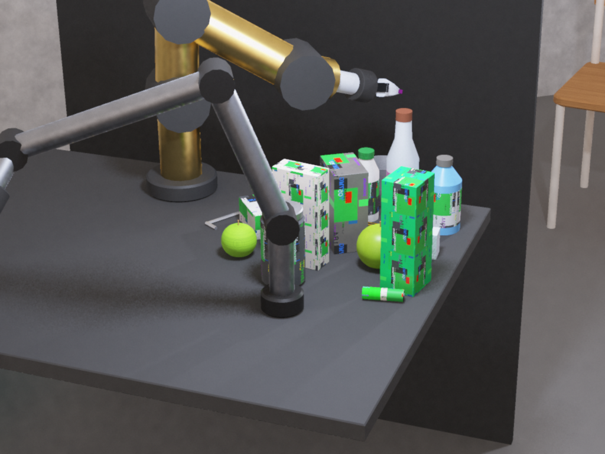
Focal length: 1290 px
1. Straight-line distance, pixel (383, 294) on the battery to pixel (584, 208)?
7.9 feet.
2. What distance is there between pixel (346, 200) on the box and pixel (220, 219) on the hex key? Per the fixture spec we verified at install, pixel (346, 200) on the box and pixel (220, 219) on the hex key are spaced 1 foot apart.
1 foot.
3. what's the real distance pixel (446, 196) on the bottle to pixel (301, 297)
1.4 feet.
